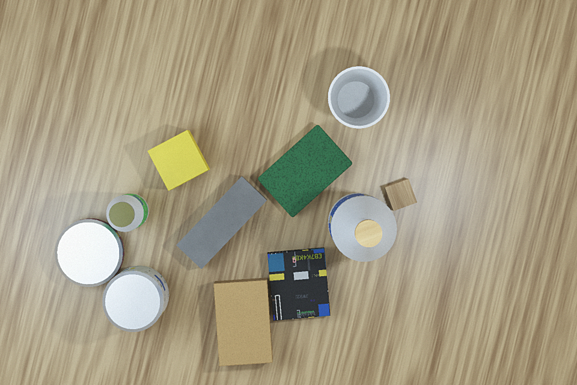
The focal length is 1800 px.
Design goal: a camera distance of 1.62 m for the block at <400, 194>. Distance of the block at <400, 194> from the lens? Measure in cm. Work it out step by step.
True size ≈ 3.1 cm
Endpoints: (388, 199), (412, 190)
Apparent size = √((412 − 388)² + (199 − 190)²) = 26 px
Depth = focal length × true size ÷ apparent size = 1800 × 3.1 ÷ 26 = 214.6 cm
